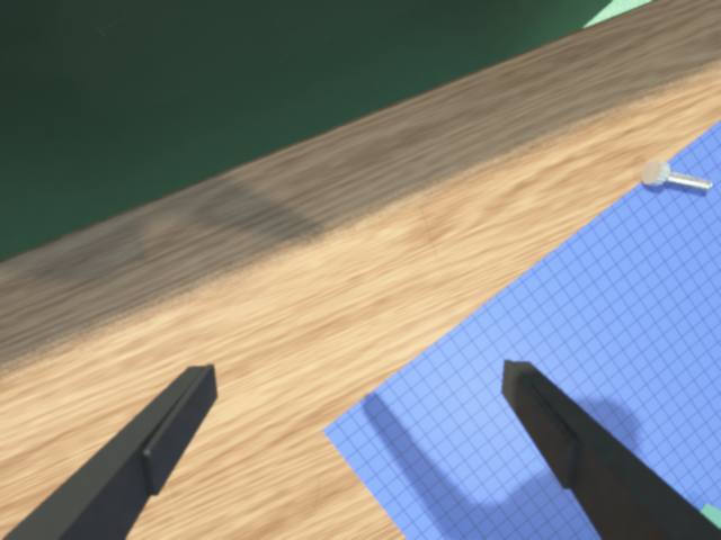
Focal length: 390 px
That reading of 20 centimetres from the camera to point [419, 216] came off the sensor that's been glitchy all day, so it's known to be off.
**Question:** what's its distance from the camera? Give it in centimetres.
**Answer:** 22.5

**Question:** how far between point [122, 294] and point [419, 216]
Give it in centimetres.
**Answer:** 16.9

